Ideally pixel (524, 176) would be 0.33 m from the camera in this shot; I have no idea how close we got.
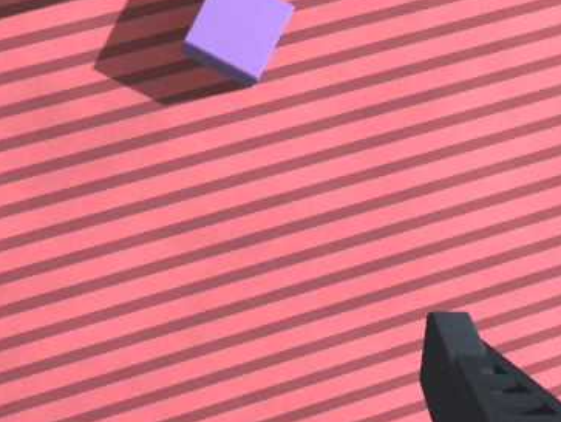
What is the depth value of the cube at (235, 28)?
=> Approximately 0.323 m.
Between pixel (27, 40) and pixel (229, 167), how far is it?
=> Approximately 0.116 m.
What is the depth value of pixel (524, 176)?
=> Approximately 0.389 m.
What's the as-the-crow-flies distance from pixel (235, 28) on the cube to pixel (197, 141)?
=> Approximately 0.065 m.
